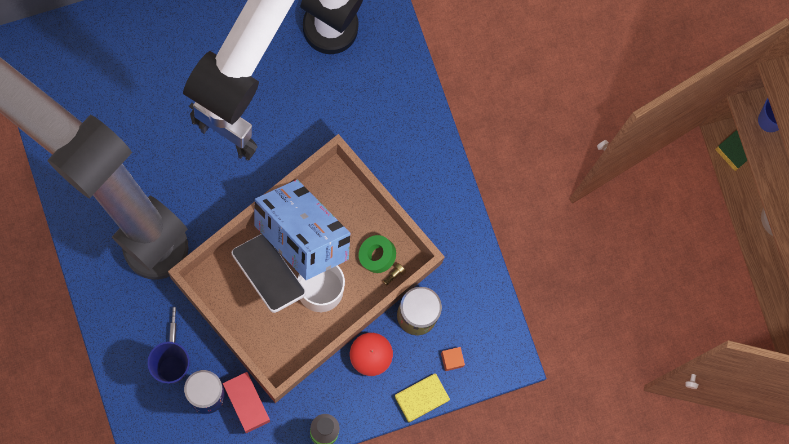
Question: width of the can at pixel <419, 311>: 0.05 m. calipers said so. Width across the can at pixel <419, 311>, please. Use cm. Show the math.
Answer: Physical size ~ 5.0 cm (your figure)
Answer: 5.0 cm
